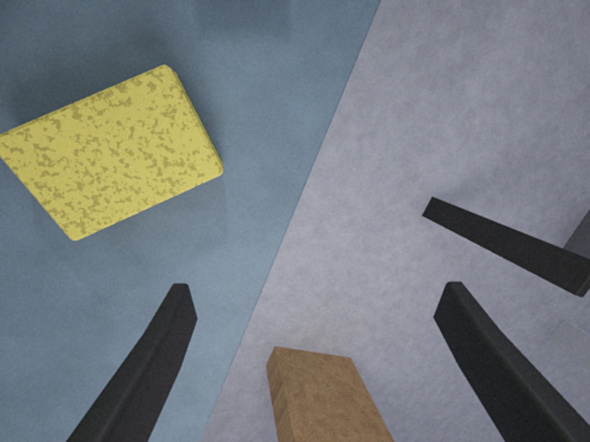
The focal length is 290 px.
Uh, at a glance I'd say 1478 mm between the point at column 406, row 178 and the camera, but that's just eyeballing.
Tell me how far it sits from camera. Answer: 1315 mm
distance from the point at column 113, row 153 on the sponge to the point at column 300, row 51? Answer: 149 mm
